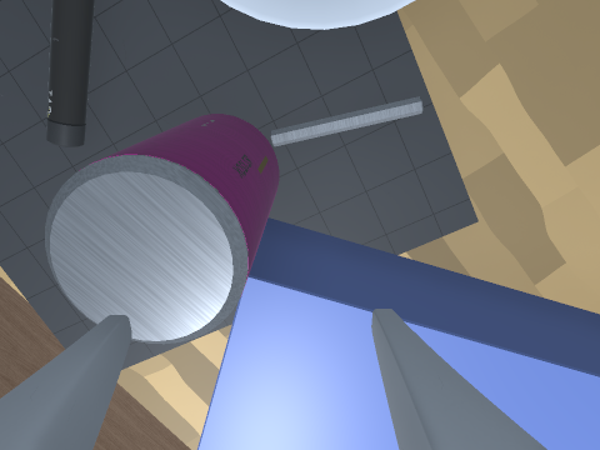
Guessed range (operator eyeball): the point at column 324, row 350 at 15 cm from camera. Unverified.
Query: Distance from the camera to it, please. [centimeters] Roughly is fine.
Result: 20
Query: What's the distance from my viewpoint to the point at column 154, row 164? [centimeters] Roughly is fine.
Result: 13
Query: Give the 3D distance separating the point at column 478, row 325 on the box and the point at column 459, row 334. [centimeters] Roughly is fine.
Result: 2
